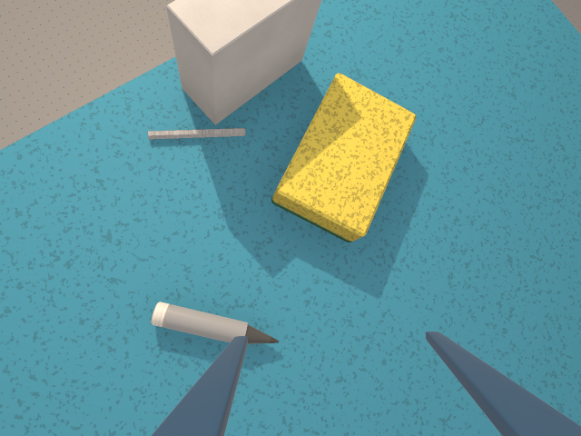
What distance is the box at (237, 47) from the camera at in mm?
231
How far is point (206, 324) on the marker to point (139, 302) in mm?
52
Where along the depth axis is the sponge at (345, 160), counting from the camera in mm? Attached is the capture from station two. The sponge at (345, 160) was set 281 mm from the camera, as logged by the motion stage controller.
281
